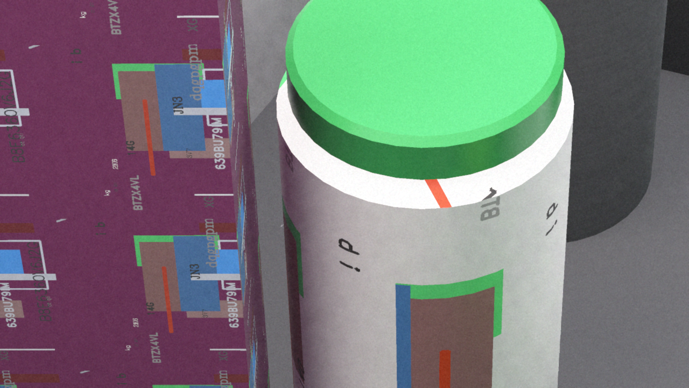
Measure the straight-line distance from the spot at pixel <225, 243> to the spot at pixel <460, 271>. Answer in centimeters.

Around 6.2 cm.

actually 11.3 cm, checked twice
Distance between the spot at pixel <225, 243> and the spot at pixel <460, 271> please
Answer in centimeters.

11.3 cm

